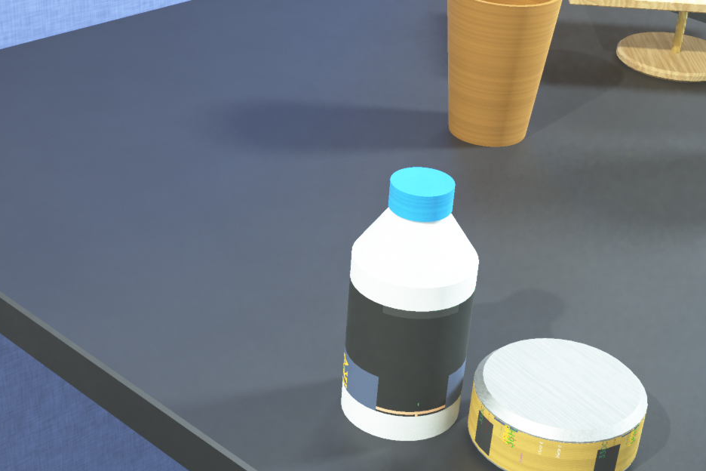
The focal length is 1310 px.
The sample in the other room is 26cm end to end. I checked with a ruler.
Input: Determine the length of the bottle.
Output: 13.5cm
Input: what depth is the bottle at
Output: 60.9cm
